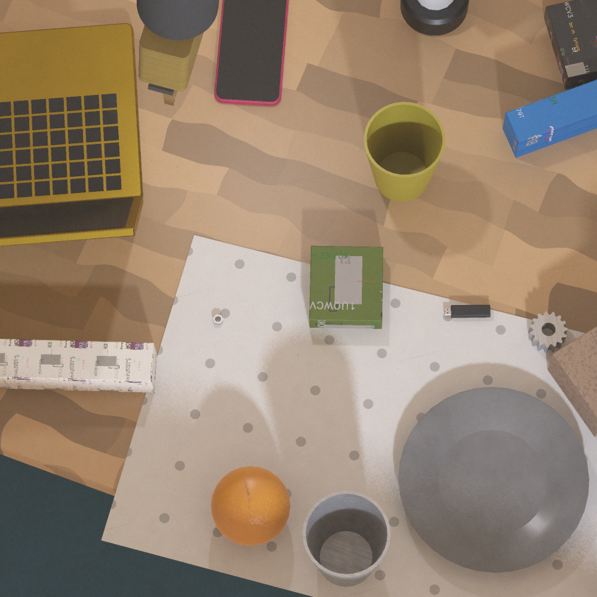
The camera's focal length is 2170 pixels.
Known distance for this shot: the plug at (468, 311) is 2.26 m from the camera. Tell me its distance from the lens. 2.26 m.
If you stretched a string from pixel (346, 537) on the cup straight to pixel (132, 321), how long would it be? 0.32 m.
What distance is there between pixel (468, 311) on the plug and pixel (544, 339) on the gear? 0.08 m.
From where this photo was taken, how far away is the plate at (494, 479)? 2.21 m.
